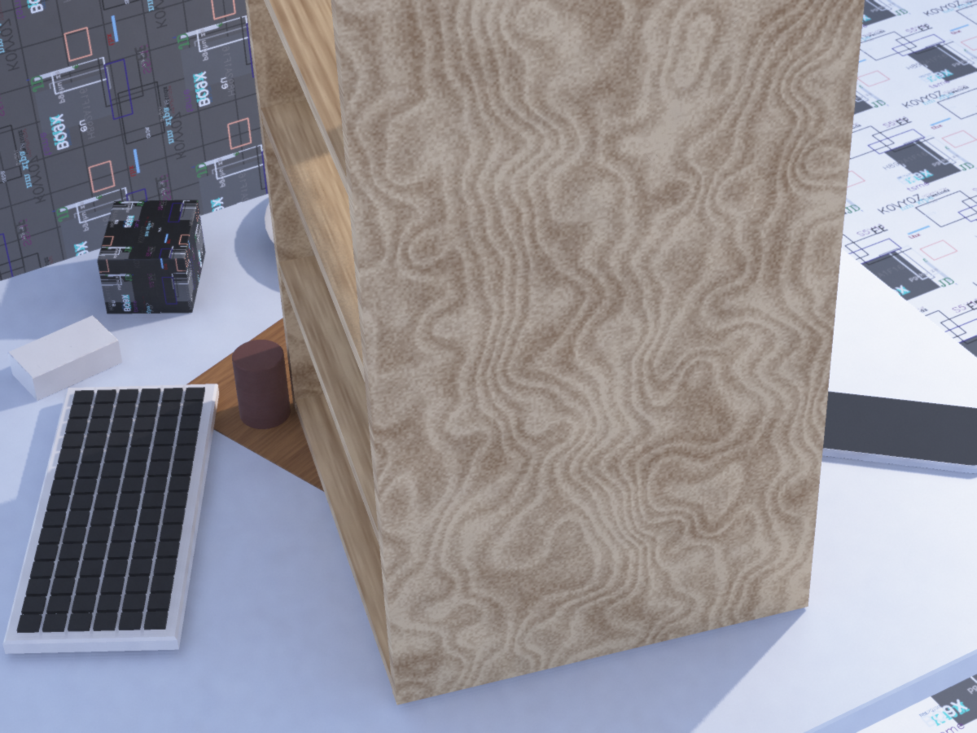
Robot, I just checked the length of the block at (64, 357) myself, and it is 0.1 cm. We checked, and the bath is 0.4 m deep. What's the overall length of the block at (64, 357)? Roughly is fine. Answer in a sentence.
I think there's been a mix-up: it looks like 0.1 m, not 0.1 cm.

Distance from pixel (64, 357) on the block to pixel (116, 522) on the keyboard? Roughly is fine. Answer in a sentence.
It comes to 0.2 m.

